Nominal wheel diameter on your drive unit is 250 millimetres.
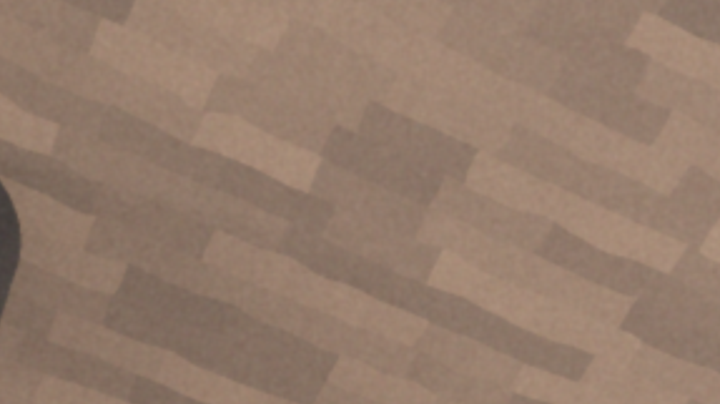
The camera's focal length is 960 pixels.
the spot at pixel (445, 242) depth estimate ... 236 millimetres
